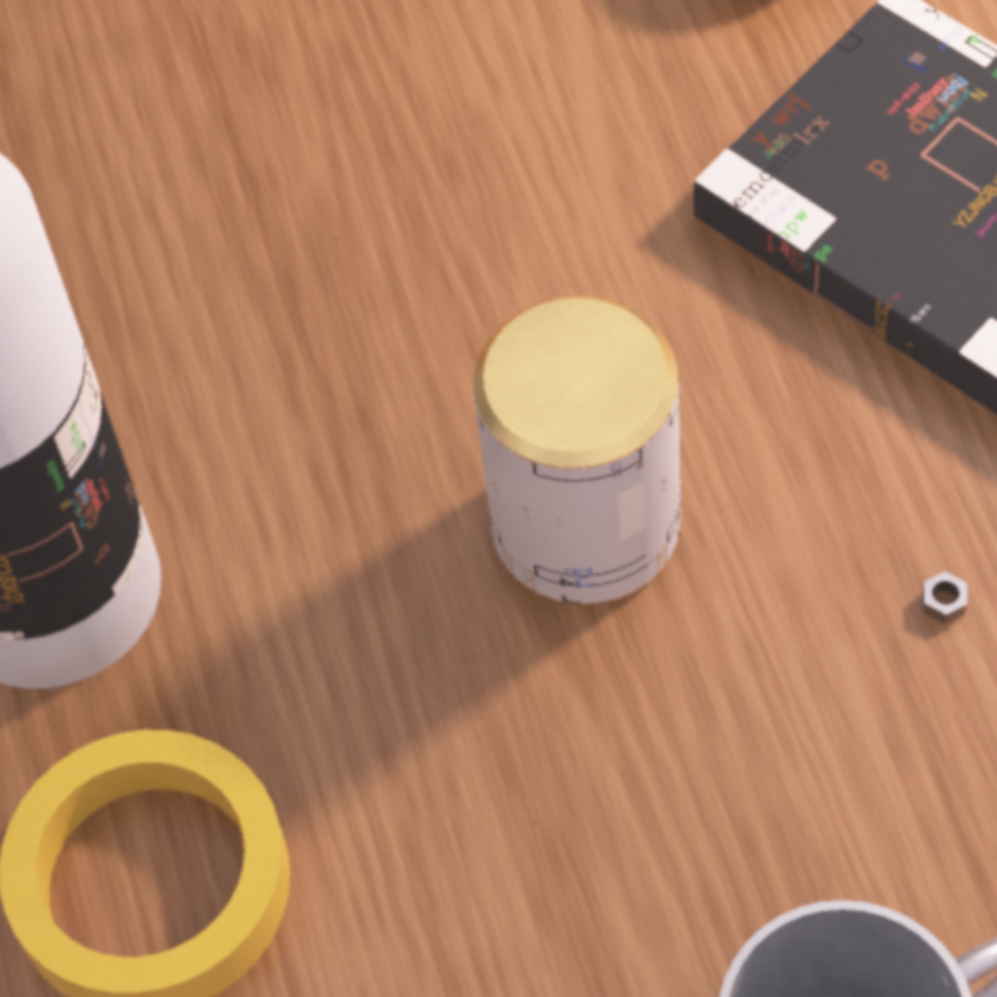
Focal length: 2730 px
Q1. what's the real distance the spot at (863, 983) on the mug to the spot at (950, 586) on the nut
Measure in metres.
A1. 0.173

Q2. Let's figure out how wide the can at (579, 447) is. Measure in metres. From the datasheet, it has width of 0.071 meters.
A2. 0.071

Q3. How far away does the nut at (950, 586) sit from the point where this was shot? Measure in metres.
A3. 1.049

